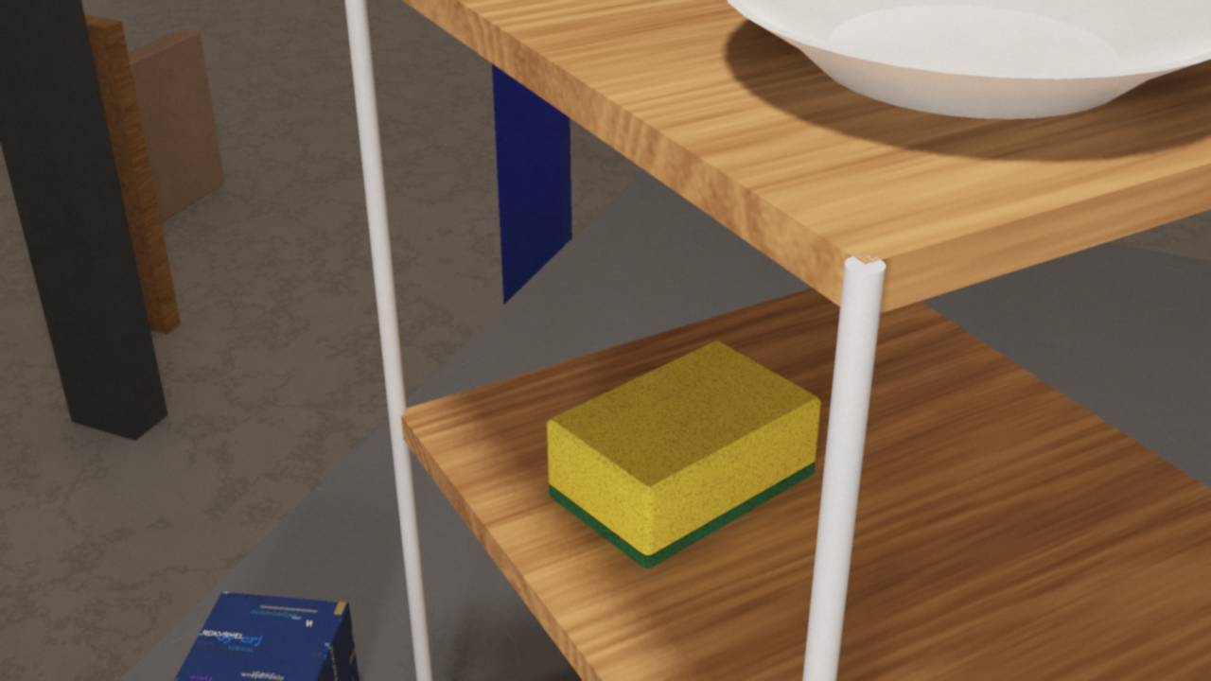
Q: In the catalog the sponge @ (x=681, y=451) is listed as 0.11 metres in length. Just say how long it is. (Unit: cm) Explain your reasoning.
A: Real size ≈ 11.0 cm, as given
Answer: 11.0 cm
